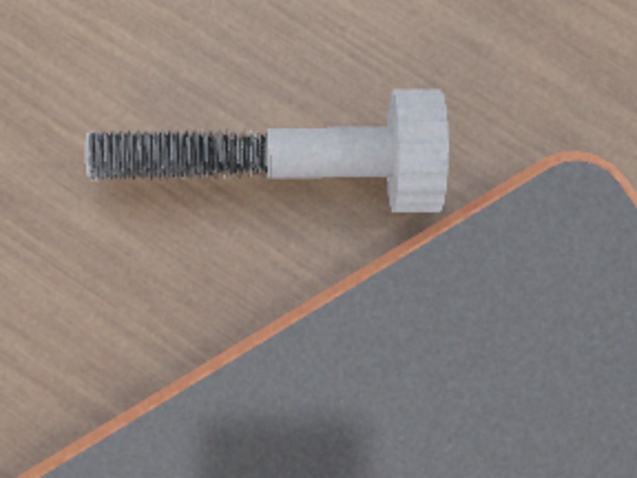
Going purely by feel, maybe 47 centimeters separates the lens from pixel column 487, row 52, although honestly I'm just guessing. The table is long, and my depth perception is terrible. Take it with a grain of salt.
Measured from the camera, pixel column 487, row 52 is 19 centimeters away.
